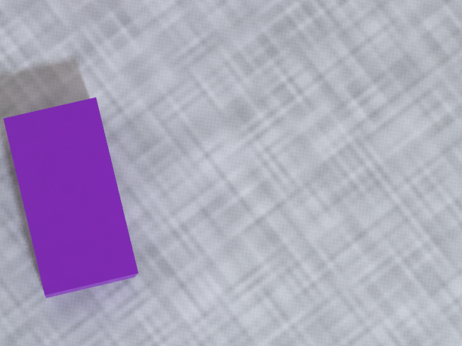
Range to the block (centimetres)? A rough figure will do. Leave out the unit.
46

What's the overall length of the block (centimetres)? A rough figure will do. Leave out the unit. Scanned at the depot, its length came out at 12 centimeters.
12

